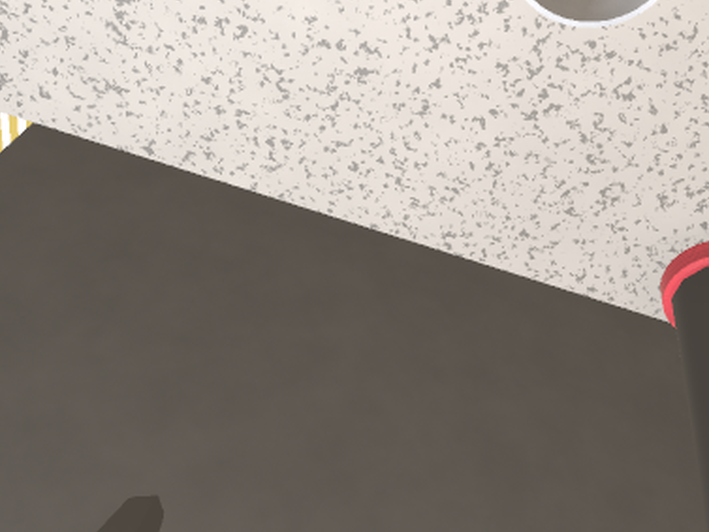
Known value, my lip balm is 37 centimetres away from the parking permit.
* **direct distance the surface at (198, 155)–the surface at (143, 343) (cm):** 22
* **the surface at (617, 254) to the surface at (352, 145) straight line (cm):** 21
